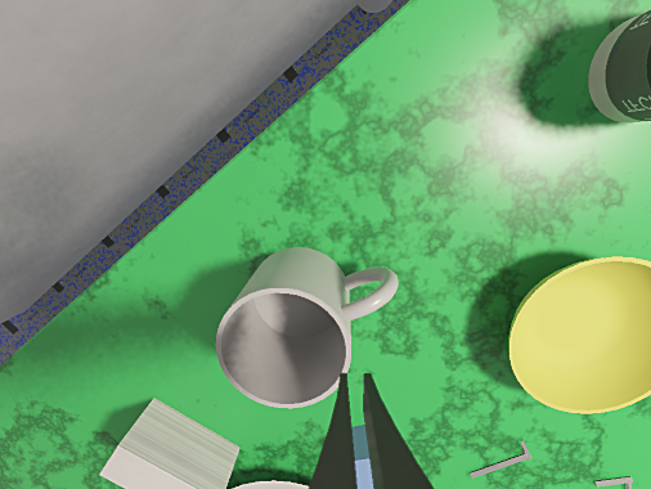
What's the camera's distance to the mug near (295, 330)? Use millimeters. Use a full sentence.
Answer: The distance from the camera to the mug near (295, 330) is 279 millimetres.
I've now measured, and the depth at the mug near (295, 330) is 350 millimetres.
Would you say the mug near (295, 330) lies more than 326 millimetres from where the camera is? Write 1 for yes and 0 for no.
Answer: 1
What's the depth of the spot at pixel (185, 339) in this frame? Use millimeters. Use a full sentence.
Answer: In camera coordinates, the spot at pixel (185, 339) has a depth of 365 millimetres.
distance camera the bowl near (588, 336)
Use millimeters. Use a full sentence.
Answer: The bowl near (588, 336) has a depth from the camera of 336 millimetres.
